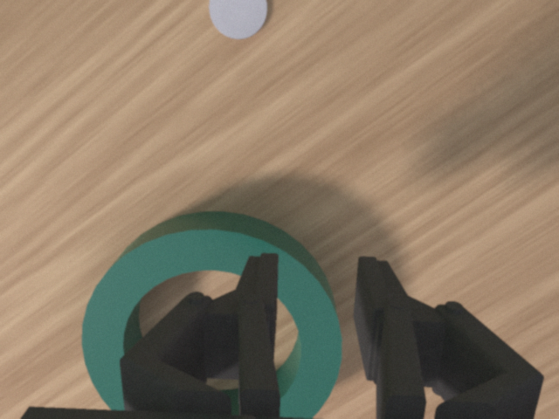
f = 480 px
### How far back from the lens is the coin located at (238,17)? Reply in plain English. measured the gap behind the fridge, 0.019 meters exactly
Approximately 0.187 meters.

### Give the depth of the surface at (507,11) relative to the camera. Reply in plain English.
Looks like 0.188 meters.

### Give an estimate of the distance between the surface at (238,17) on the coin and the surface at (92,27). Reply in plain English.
Just about 0.058 meters.

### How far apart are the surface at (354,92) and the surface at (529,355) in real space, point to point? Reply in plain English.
I get 0.154 meters.

